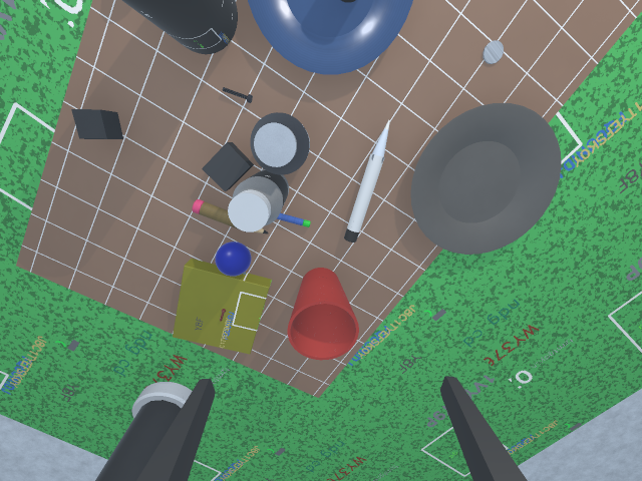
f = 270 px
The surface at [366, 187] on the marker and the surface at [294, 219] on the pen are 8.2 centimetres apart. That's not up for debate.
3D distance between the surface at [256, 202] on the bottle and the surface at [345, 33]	17.5 centimetres
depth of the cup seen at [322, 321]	29.7 centimetres
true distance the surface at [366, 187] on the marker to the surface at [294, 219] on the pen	8.2 centimetres
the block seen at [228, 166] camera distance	25.8 centimetres
